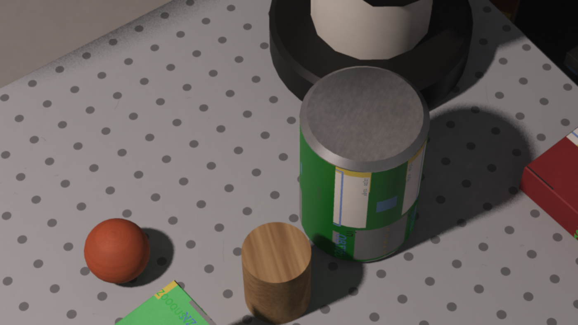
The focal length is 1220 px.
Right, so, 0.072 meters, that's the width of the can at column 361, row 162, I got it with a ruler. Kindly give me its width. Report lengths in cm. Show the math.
Real size ≈ 7.2 cm (your figure)
No estimate is needed, so the answer is 7.2 cm.
